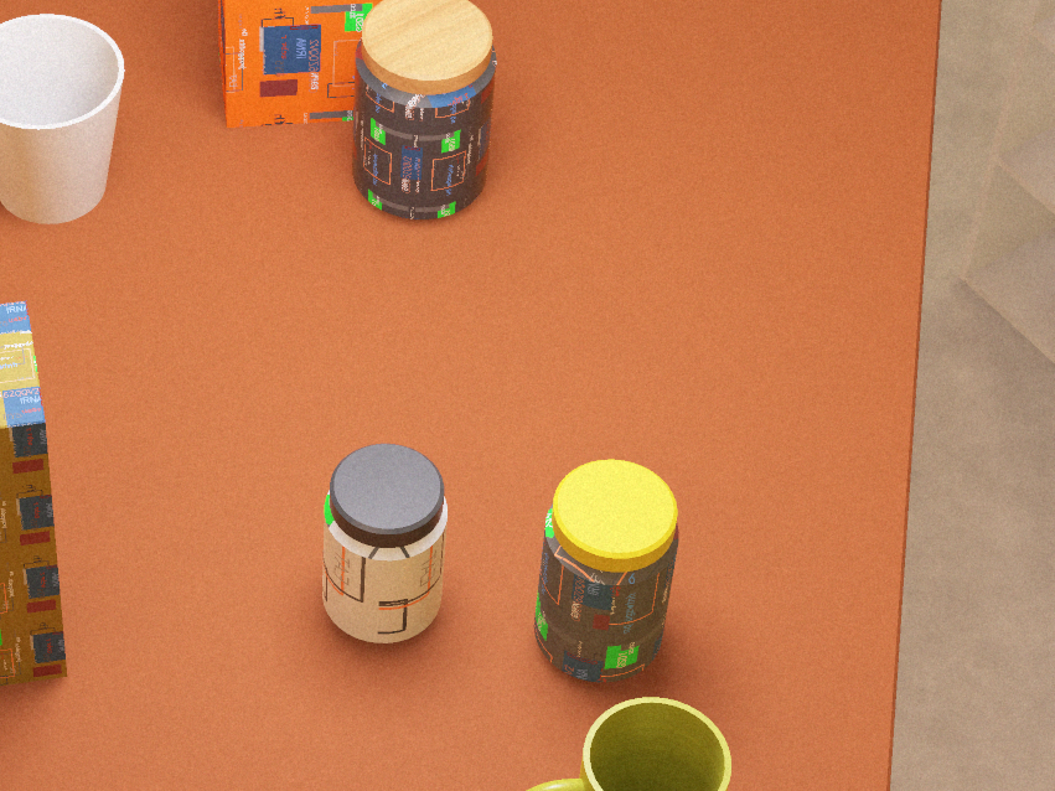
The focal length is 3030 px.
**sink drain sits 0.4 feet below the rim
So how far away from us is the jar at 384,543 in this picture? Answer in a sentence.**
The jar at 384,543 sits about 4.8 feet away.

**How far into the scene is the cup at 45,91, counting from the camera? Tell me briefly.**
Roughly 5.7 feet.

